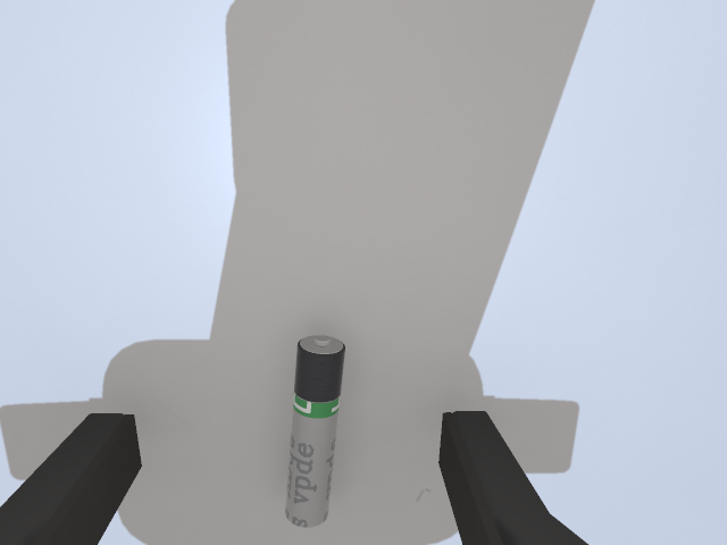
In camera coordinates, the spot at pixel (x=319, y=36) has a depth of 9 cm.
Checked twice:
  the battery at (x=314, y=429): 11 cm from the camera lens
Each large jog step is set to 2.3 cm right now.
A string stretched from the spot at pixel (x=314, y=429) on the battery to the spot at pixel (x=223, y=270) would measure 4 cm.
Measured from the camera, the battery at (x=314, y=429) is 11 cm away.
